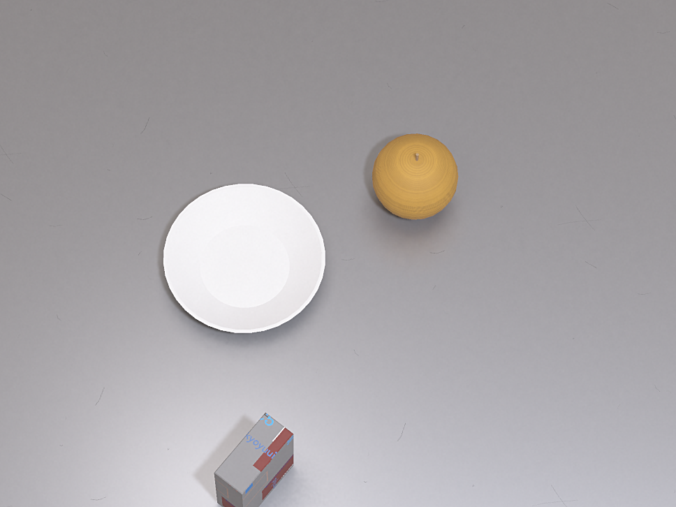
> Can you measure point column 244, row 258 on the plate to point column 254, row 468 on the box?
About 0.23 m.
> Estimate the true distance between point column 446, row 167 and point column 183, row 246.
About 0.24 m apart.
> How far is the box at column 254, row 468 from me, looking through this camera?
It's roughly 1.94 m from the lens.
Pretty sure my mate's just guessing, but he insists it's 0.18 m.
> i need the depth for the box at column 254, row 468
1.94 m or so.
